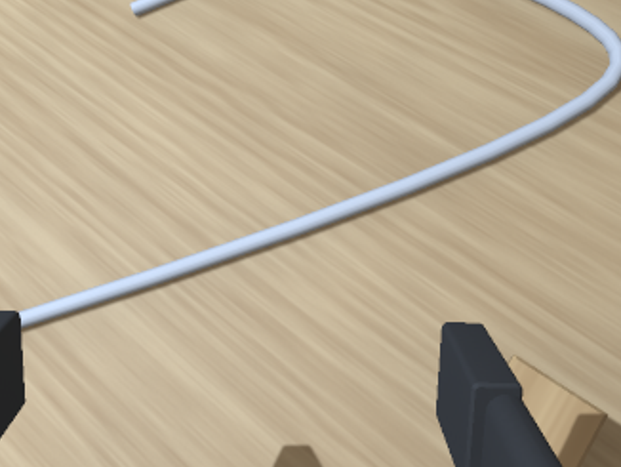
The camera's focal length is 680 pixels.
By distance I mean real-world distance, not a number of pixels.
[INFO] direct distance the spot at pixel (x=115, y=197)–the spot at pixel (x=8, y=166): 4.4cm.
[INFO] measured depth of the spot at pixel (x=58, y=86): 24.6cm.
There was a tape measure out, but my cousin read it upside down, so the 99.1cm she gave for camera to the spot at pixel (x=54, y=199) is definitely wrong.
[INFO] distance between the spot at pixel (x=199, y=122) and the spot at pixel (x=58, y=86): 5.9cm.
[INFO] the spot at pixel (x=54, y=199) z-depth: 23.2cm.
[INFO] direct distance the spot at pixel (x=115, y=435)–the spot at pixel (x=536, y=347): 12.3cm.
